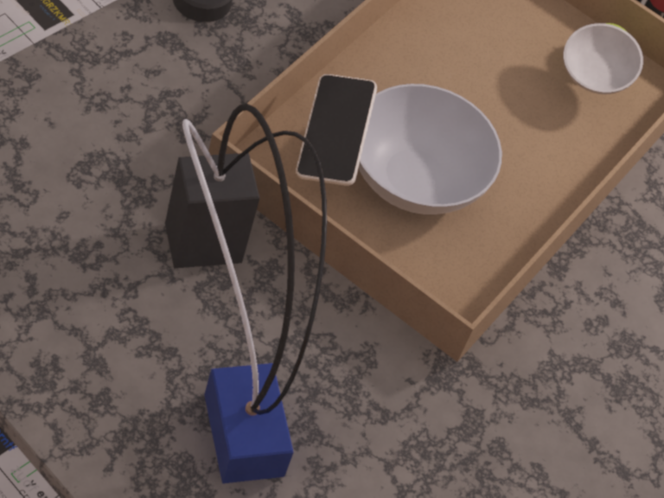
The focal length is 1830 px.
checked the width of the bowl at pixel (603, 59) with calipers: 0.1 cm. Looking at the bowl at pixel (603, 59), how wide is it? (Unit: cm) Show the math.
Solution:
0.1 cm can't be right, so I'll go by the picture.
Distance from the camera ~ 243.7 cm
Opposite edges: (564, 58), (642, 58)
Size in pixels = 642 - 564 = 78 px
True size = distance from the camera * size in pixels / focal length = 243.7 * 78 / 1830 = 10.4 cm
